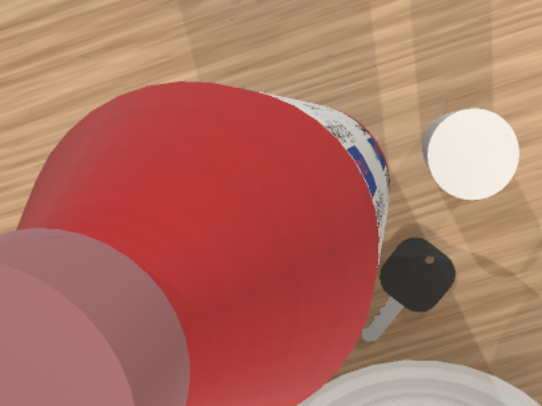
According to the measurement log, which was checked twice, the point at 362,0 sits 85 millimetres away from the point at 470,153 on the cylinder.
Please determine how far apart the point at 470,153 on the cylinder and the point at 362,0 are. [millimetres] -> 85 millimetres
